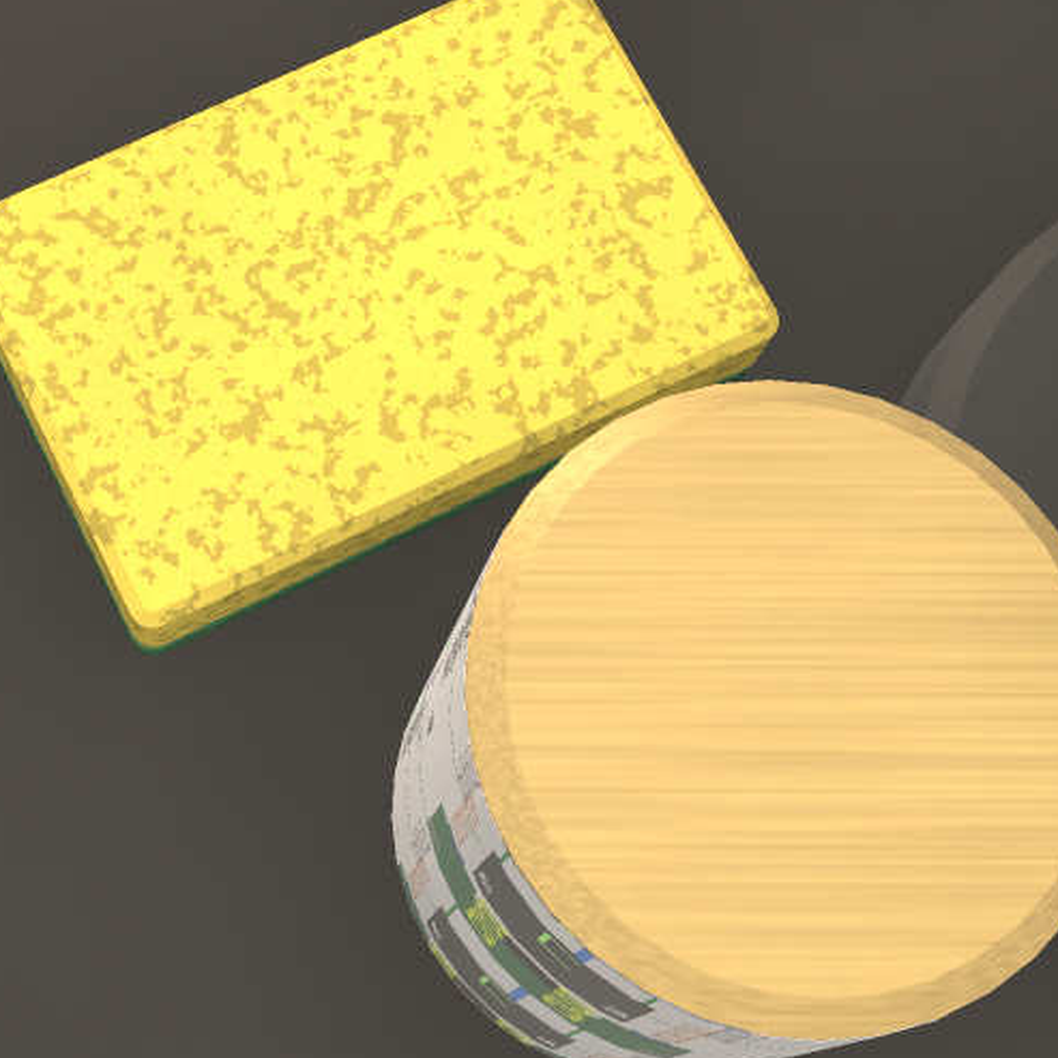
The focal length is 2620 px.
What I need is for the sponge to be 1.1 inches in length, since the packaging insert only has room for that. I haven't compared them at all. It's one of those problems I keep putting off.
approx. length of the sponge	4.3 inches
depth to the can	11.3 inches
